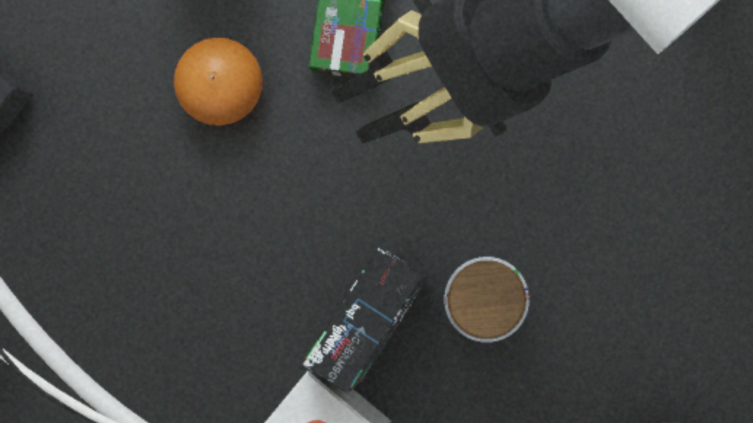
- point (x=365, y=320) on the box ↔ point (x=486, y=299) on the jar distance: 0.1m
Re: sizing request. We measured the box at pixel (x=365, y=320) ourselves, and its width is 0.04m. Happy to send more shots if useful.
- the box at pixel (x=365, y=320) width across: 0.04m
